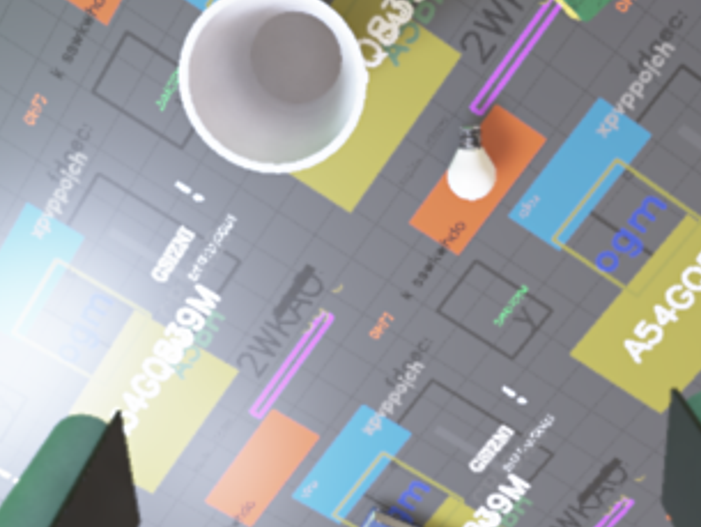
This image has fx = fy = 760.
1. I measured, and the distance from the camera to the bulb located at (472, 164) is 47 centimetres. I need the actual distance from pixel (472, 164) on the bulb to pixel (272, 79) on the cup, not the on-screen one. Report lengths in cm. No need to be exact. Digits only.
14
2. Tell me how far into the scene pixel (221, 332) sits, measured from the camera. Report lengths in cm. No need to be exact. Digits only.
55
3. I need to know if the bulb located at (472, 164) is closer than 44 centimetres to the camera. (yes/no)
No
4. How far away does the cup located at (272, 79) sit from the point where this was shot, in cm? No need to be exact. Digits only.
48
